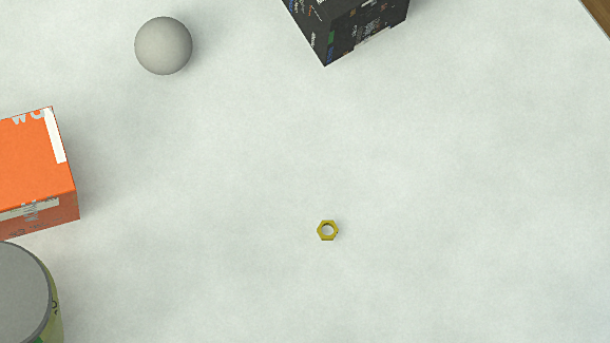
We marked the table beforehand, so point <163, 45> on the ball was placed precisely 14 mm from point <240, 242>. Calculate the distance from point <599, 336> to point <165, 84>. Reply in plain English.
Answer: Roughly 34 cm.
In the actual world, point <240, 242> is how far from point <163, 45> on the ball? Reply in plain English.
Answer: That 14 mm doesn't fit this picture. I'd estimate 14 cm.
